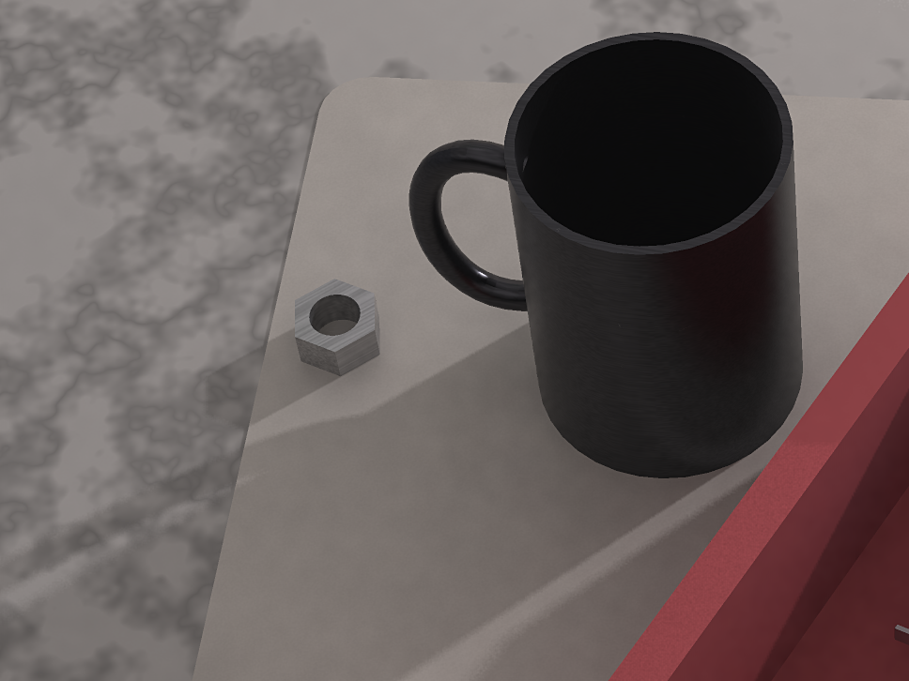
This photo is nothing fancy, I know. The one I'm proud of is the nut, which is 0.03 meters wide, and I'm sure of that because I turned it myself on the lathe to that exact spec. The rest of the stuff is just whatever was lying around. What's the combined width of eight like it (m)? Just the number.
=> 0.24
